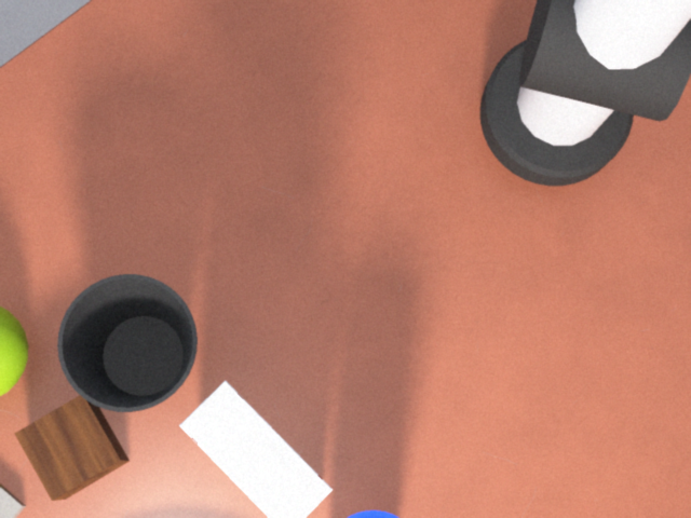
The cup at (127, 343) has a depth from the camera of 88.9 cm.
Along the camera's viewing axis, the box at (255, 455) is 70.5 cm out.
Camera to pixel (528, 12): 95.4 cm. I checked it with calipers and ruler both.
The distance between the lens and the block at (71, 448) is 82.6 cm.
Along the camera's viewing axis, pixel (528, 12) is 95.4 cm out.
